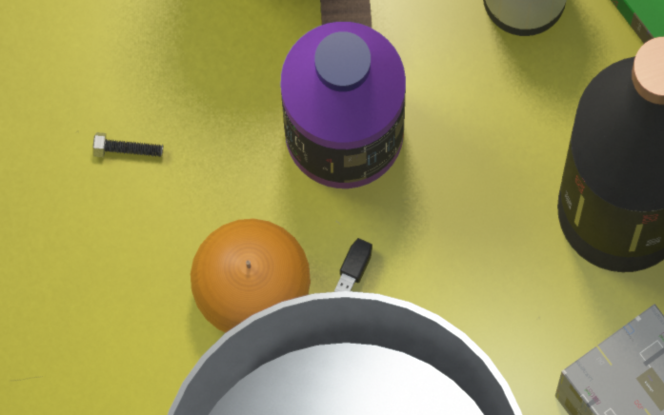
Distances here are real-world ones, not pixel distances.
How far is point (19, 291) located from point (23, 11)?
~0.17 m

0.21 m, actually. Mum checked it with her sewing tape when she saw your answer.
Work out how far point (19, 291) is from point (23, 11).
0.21 m

